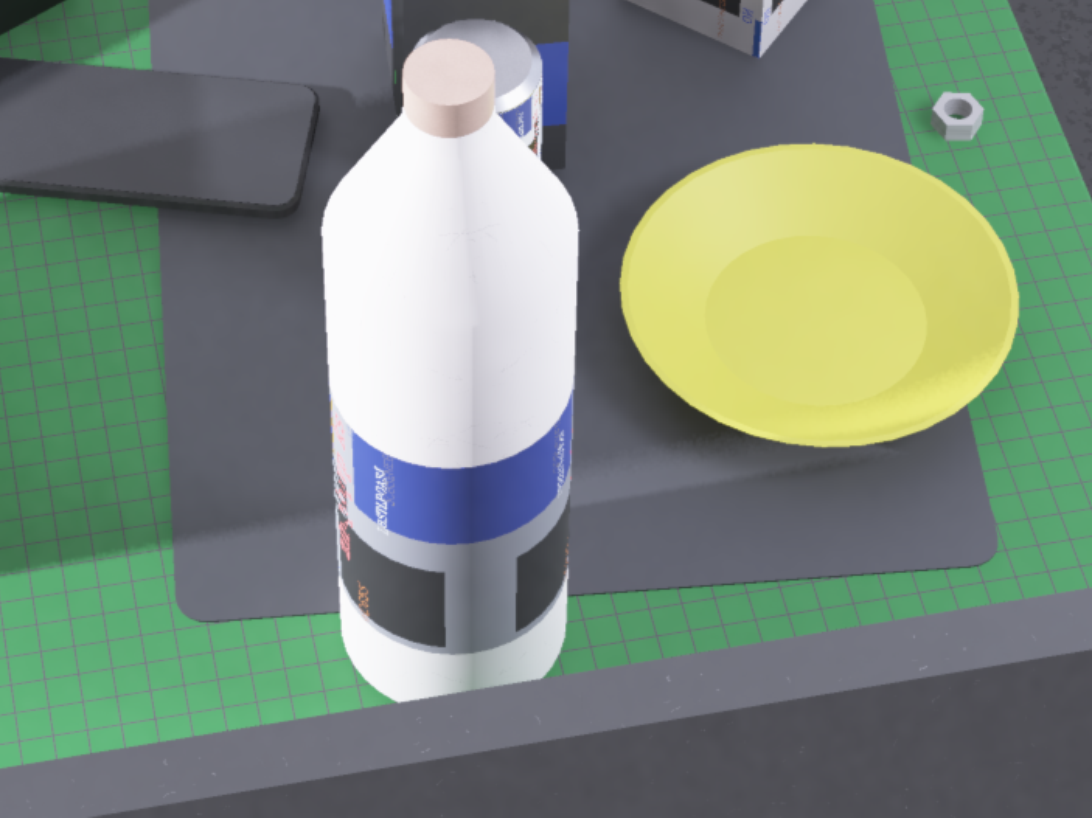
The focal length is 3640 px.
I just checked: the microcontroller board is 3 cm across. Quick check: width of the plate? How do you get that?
Distance: about 150.5 cm
Opposite edges: (622, 295), (1018, 295)
Apparent span = 1018 - 622 = 396 px
True span = distance * apparent span / focal length = 150.5 * 396 / 3640 = 16.4 cm
